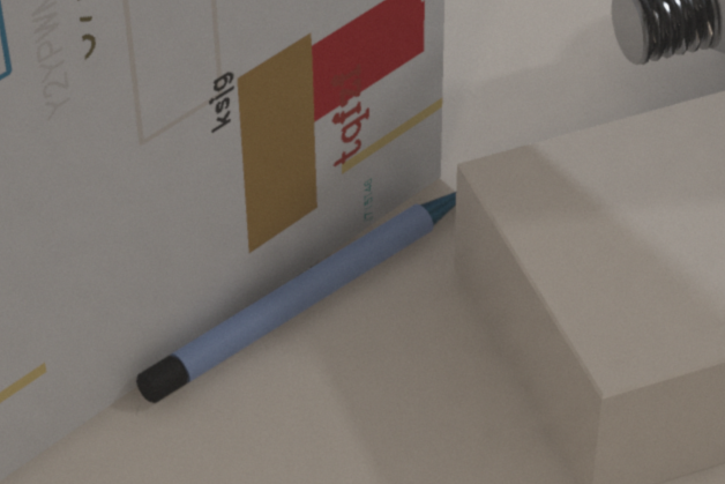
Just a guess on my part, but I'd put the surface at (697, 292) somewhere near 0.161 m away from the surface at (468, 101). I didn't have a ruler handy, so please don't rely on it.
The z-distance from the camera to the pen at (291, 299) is 0.605 m.
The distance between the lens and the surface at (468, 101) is 0.678 m.
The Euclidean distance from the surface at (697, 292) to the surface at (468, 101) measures 0.144 m.
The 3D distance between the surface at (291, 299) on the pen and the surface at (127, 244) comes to 0.068 m.
